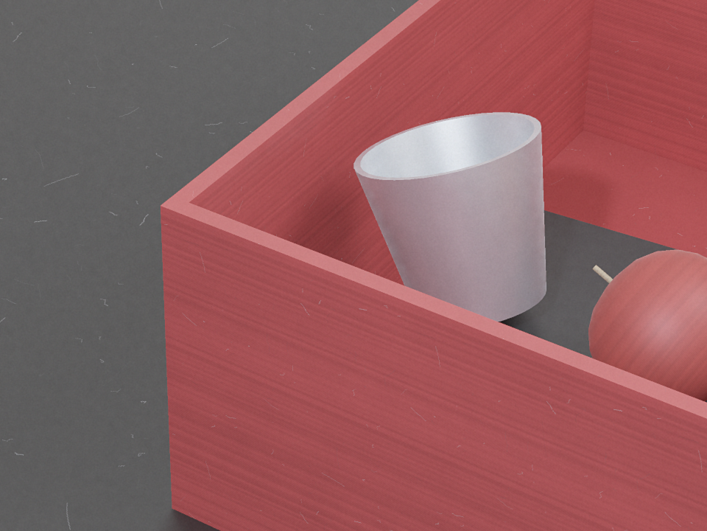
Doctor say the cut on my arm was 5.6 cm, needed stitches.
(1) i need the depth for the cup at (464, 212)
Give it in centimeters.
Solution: 100.2
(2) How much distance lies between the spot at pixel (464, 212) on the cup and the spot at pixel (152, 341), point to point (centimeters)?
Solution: 23.7
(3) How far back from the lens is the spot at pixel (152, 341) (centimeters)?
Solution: 117.4
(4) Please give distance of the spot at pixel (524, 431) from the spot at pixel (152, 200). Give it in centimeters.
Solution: 41.1
